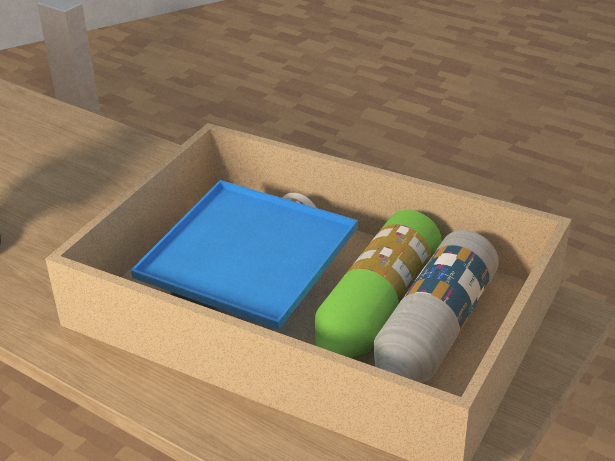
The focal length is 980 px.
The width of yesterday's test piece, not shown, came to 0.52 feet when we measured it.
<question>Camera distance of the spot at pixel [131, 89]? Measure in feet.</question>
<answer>12.5</answer>
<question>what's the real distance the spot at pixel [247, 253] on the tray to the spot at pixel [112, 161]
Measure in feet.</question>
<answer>1.5</answer>
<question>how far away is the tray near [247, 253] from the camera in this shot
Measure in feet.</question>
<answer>4.5</answer>
